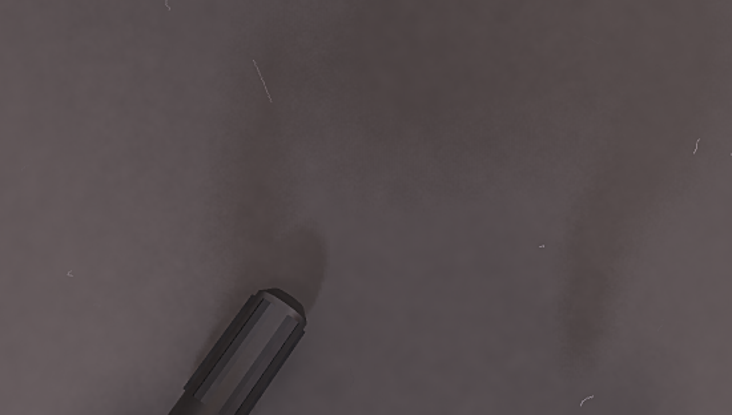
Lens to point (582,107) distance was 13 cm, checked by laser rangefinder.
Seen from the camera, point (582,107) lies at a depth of 13 cm.
